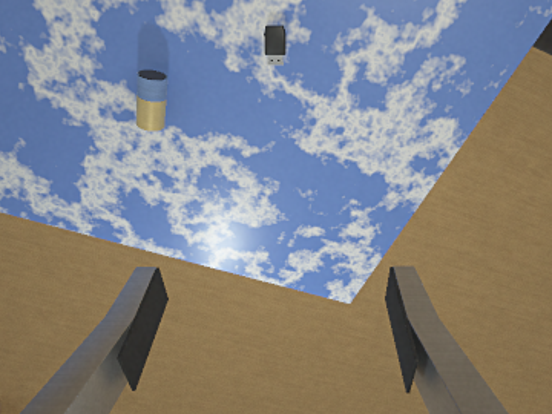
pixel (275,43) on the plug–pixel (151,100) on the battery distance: 0.122 m
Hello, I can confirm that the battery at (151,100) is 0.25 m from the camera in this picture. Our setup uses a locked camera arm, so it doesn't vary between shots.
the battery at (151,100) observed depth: 0.25 m
